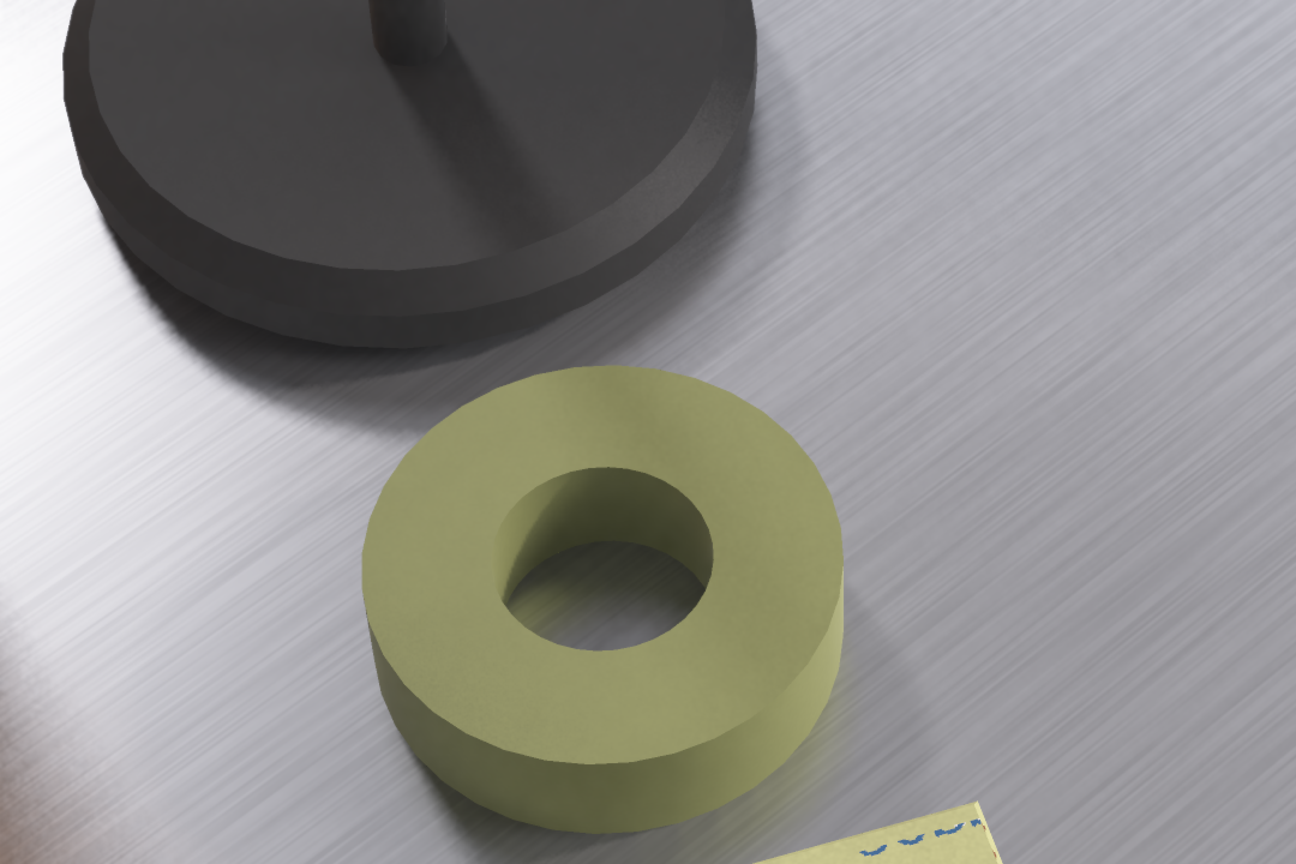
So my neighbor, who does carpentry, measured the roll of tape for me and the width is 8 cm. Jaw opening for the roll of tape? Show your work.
Real size ≈ 8.0 cm (your figure)
So the width is 8.0 cm.
